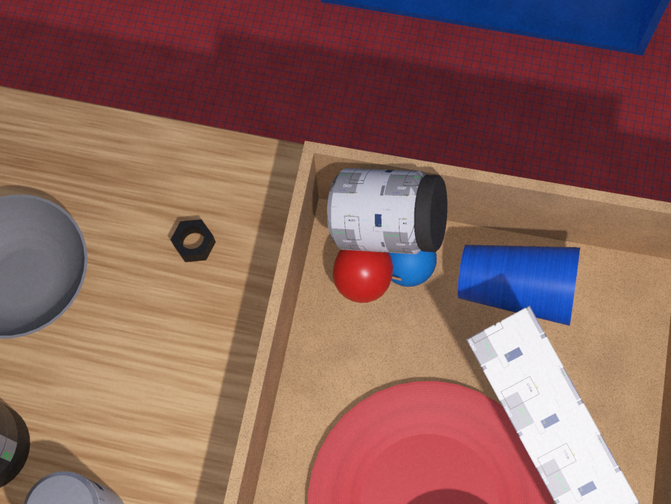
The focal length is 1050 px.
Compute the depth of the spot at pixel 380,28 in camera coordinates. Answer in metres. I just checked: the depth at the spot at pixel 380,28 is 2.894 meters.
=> 2.894
